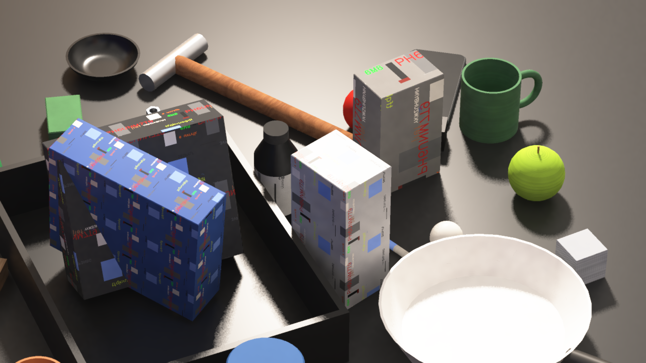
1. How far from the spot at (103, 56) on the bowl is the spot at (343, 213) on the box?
0.59 meters.
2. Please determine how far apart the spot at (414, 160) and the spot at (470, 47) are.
0.3 meters.
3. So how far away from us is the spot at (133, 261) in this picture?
2.57 meters.
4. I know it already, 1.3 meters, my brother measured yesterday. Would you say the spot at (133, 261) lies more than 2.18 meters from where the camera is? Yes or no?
No.
